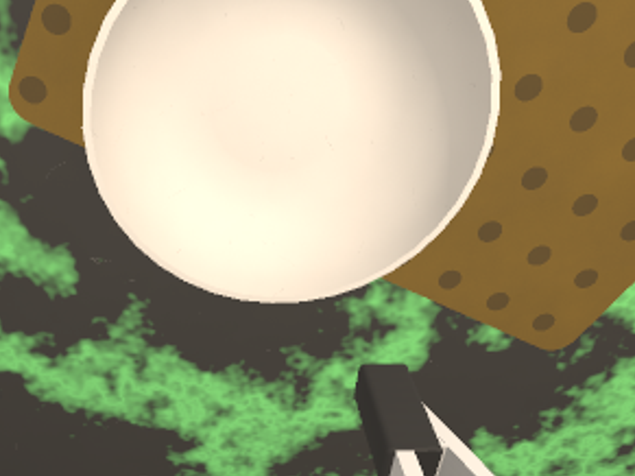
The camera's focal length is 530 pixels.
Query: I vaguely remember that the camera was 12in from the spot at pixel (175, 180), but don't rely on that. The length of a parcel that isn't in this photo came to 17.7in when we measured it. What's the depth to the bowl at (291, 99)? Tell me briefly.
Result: Its depth is about 8.9in.
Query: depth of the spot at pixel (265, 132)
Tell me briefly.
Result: The spot at pixel (265, 132) sits about 9.1in away.
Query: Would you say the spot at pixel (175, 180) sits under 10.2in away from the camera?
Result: Yes
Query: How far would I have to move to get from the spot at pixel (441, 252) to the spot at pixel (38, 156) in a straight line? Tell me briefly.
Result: About 7.9in, straight-line.
